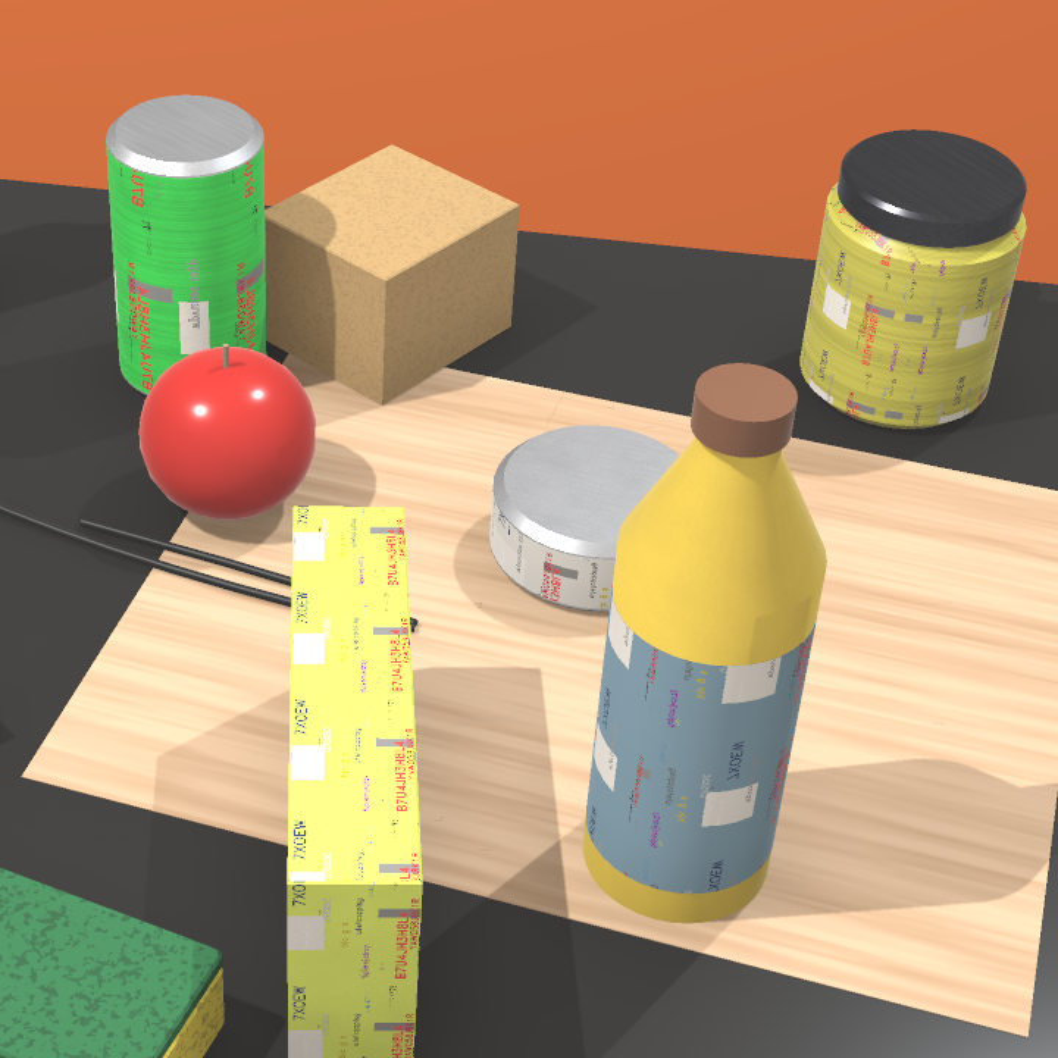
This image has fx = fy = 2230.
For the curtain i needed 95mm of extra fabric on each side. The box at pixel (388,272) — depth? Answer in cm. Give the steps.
Actual size ~ 12.4 cm
Edge pixels: (269, 341), (503, 197)
Size in the image = sqrt((503 - 269)**2 + (341 - 197)**2) = 275 px
Depth = focal length * actual size / size in the image = 2230 * 12.4 / 275 = 100.6 cm
